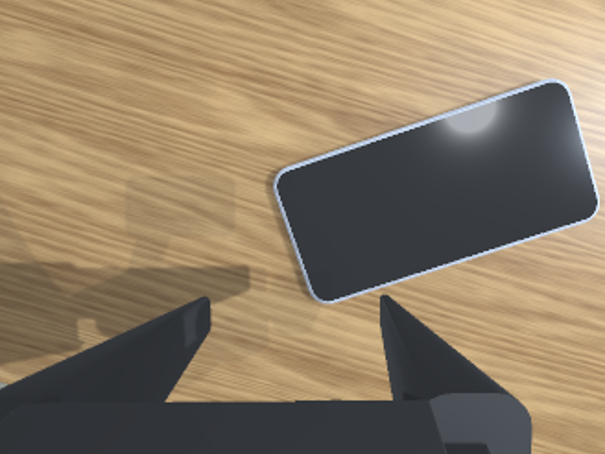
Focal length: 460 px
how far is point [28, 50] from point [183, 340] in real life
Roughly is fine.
About 19 centimetres
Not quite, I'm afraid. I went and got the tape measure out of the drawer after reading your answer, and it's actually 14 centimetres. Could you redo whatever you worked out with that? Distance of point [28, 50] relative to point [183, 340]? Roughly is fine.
14 centimetres
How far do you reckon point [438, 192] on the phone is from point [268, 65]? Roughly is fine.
About 8 centimetres
